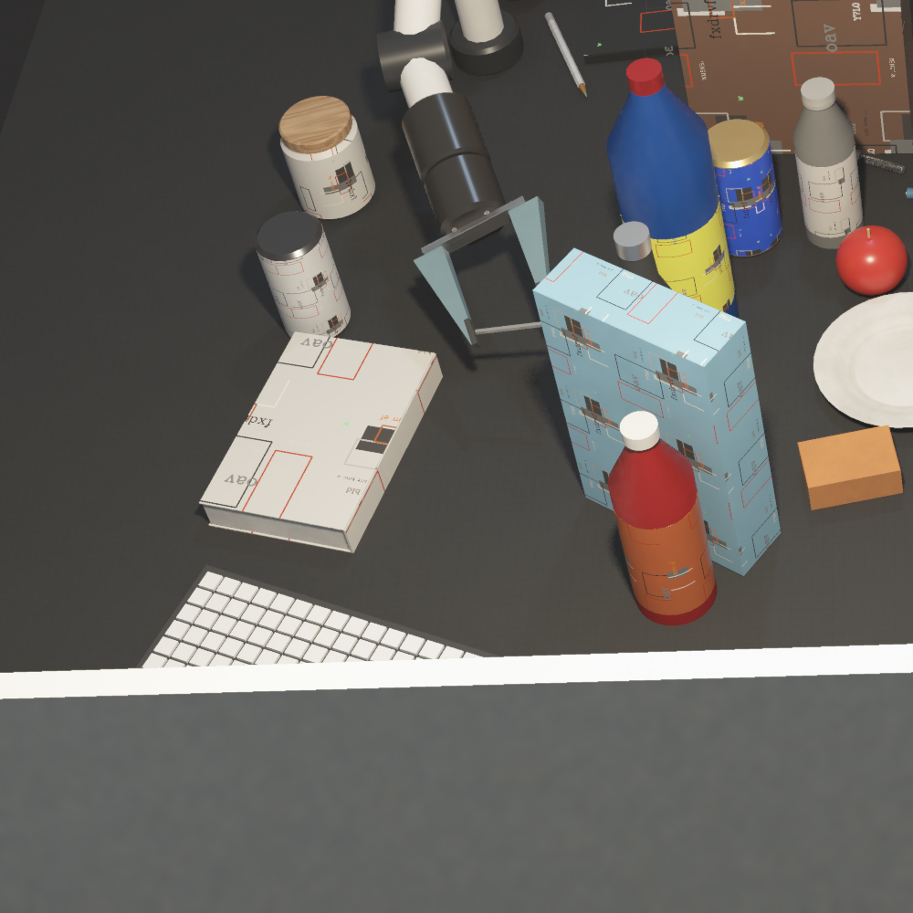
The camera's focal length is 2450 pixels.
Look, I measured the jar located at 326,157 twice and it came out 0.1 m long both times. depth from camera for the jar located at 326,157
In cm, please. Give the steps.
Actual size = 10.0 cm (your figure)
Opposite edges: (307, 99), (345, 215)
Apparent size = √((345 − 307)² + (215 − 99)²) = 122 px
Distance from the camera = focal length × actual size / apparent size = 2450 × 10.0 / 122 = 200.8 cm
